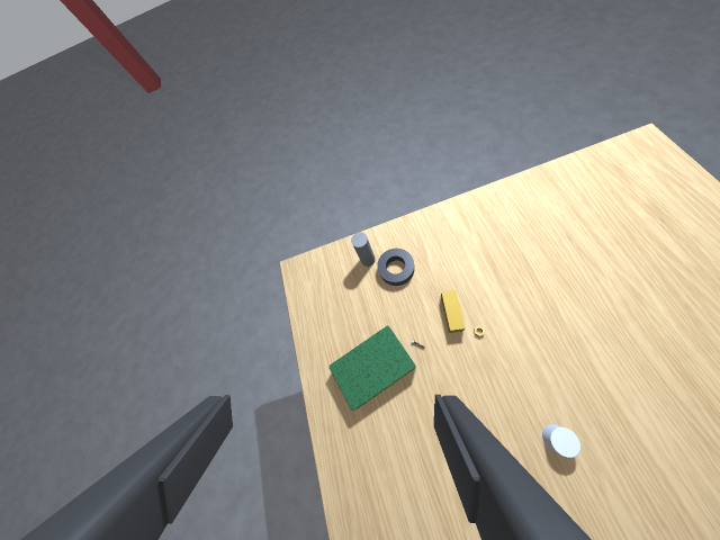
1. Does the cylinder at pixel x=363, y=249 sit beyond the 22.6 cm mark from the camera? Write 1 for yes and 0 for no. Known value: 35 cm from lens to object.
1
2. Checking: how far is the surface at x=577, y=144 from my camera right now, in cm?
About 111.4 cm.
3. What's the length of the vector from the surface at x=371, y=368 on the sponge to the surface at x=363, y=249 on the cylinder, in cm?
About 14.7 cm.
